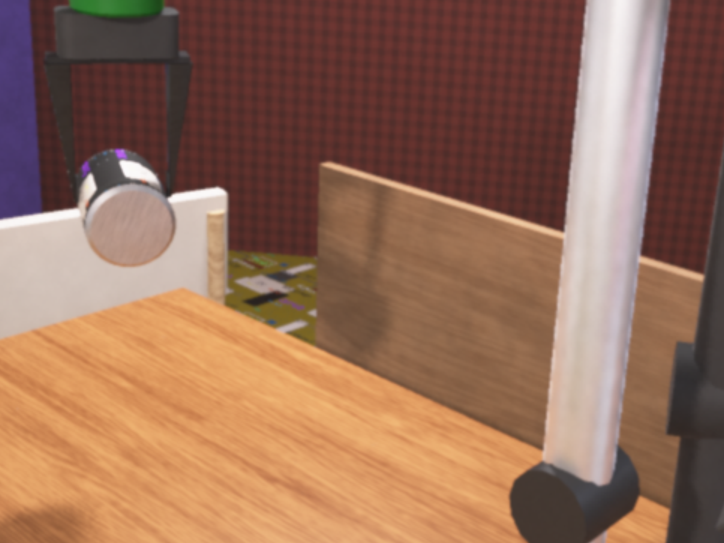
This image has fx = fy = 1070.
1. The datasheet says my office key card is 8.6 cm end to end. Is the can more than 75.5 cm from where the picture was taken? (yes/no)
yes
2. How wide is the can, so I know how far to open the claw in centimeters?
About 7 cm.
